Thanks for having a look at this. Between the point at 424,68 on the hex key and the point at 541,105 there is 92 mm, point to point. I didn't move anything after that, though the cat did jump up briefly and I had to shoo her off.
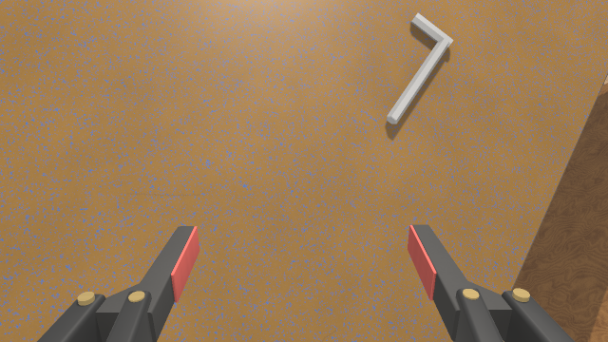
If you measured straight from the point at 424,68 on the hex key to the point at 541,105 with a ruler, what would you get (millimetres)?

92 mm

